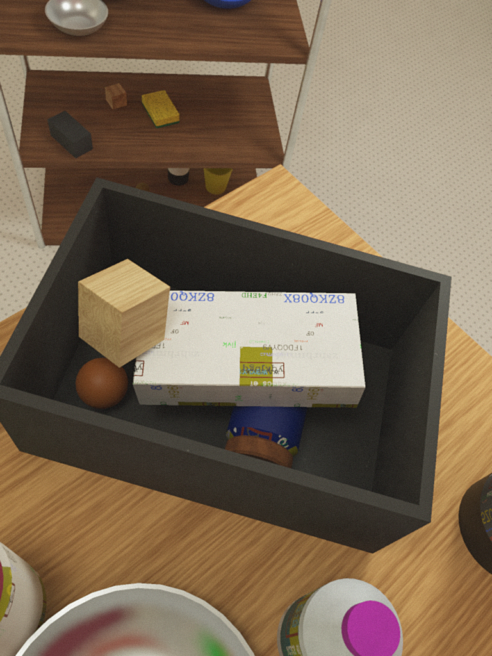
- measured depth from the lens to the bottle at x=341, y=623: 0.339 m.
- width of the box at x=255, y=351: 0.09 m.
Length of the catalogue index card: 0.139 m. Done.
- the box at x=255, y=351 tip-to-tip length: 0.158 m.
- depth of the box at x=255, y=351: 0.444 m.
